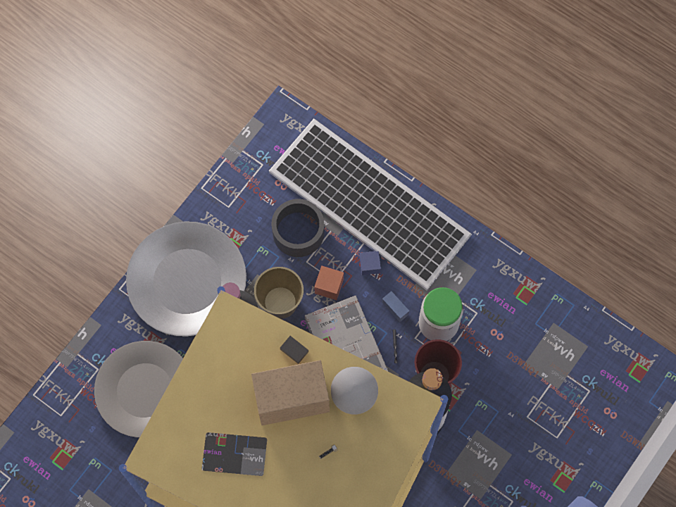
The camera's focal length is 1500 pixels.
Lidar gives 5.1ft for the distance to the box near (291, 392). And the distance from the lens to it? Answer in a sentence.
The answer is 5.1ft.
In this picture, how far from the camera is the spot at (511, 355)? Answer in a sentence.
The depth is 6.6ft.
